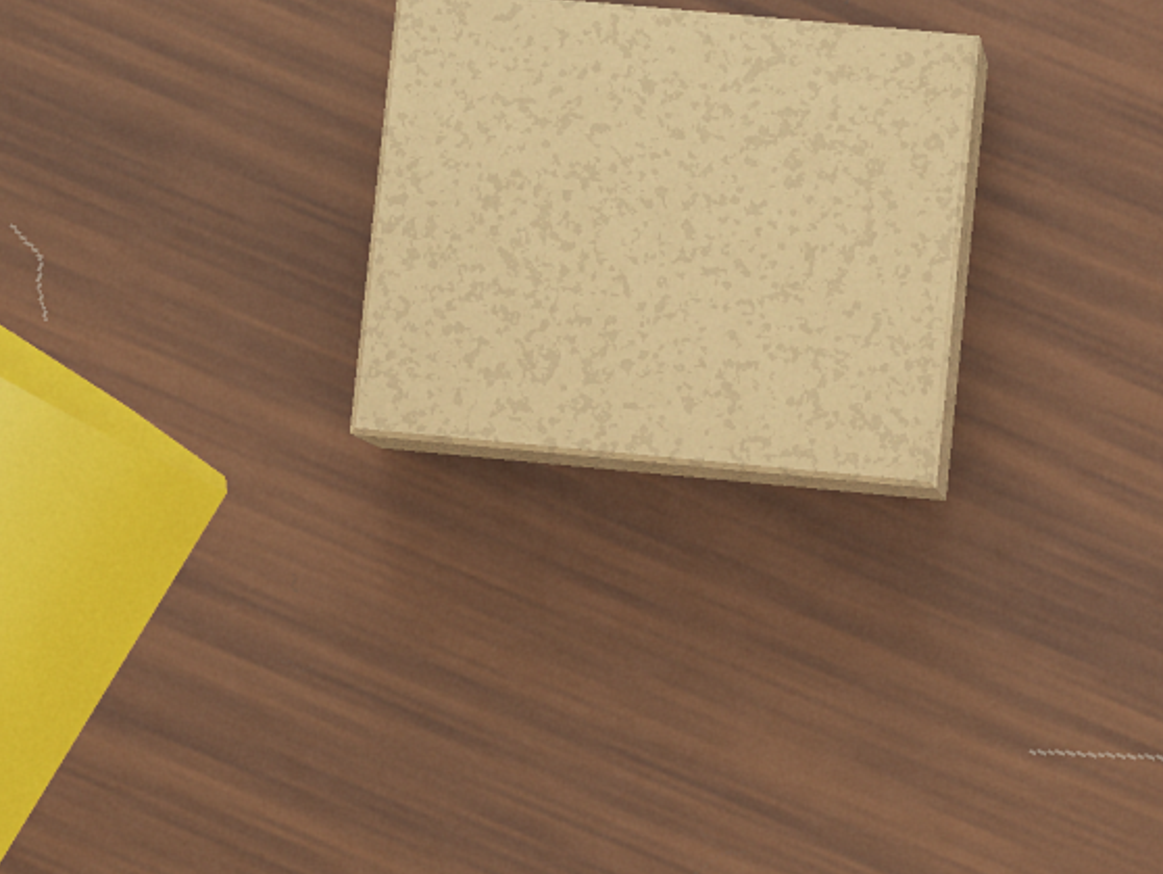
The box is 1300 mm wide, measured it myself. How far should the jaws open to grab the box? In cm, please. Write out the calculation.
1300 mm can't be right, so I'll go by the picture.
Distance: about 64.6 cm
Opposite edges: (374, 213), (968, 268)
Span in pixels = sqrt((968 - 374)^2 + (268 - 213)^2) = 597 px
Focal length: about 4980 px
True span = distance * span in pixels / focal length = 64.6 * 597 / 4980 = 7.7 cm
